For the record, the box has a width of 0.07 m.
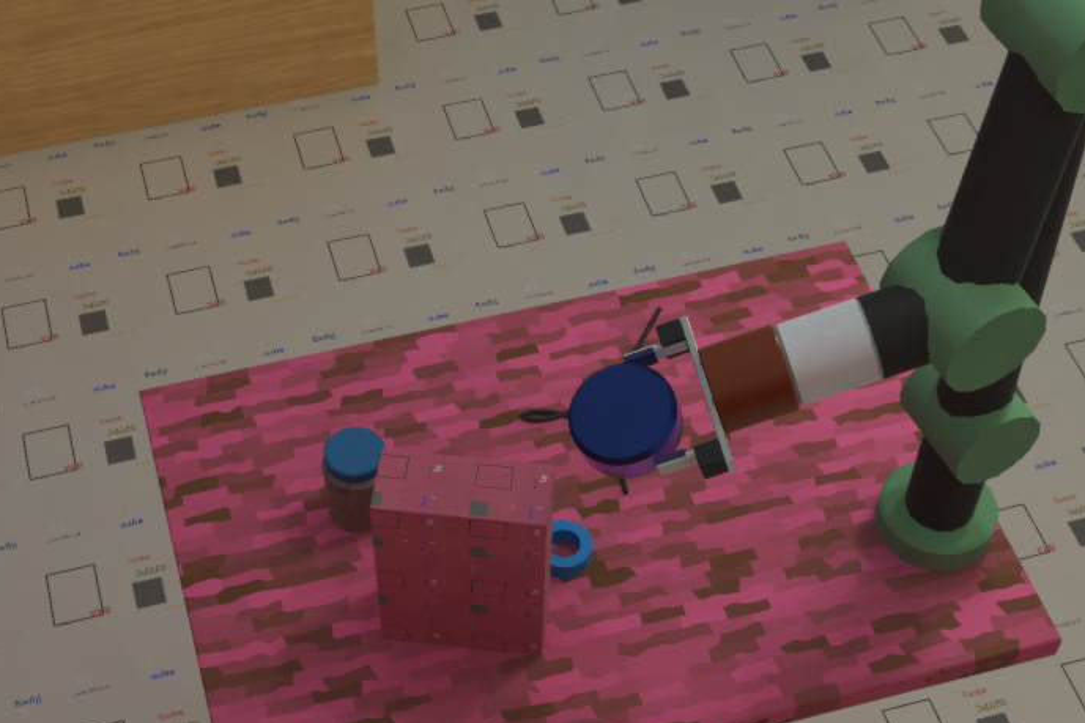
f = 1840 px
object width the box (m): 0.07
